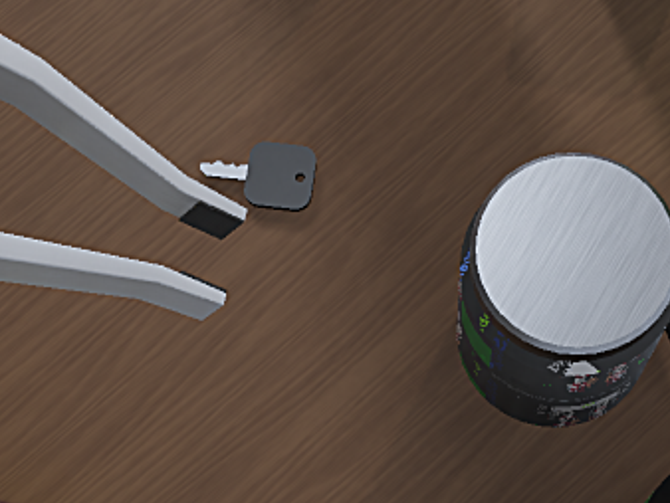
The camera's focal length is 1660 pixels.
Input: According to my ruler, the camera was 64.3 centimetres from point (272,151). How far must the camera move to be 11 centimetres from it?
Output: 53.3 centimetres.
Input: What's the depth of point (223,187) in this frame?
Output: 64.4 centimetres.
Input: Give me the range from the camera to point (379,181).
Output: 64.1 centimetres.
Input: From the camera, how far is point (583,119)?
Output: 64.3 centimetres.
